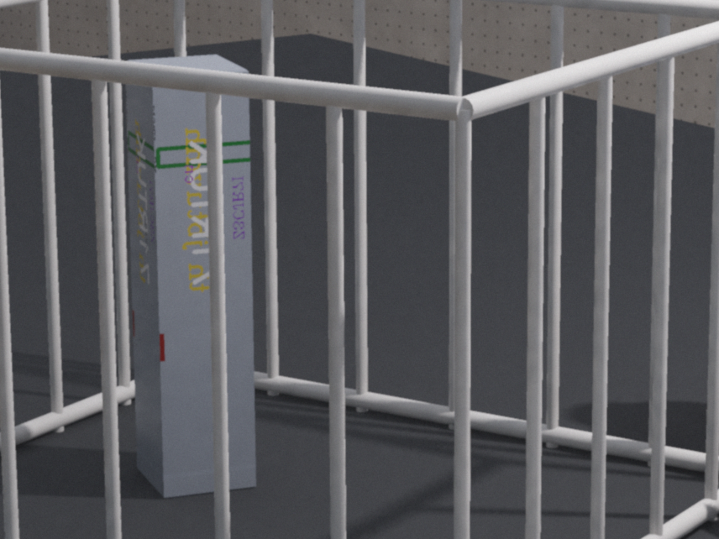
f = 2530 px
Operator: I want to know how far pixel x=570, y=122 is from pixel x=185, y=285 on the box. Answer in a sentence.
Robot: A straight line from pixel x=185, y=285 on the box to pixel x=570, y=122 would be 34.4in long.
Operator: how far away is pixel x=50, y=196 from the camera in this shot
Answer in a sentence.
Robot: The camera depth at pixel x=50, y=196 is 44.5in.
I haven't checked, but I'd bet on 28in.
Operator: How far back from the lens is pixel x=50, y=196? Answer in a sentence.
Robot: Measured from the camera, pixel x=50, y=196 is 44.5in away.
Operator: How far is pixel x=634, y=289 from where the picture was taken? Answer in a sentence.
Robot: Measured from the camera, pixel x=634, y=289 is 55.1in away.
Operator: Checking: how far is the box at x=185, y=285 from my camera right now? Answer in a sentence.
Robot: The camera is separated from the box at x=185, y=285 by 41.2in.
